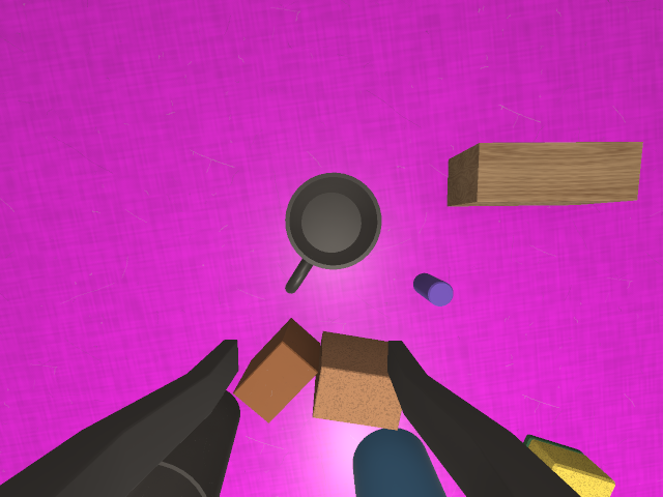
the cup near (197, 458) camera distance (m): 0.19
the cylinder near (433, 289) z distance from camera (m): 0.226
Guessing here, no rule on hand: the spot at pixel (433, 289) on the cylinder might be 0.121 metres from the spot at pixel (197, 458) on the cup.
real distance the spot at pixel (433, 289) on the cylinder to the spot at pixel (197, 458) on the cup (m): 0.23
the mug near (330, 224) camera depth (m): 0.257
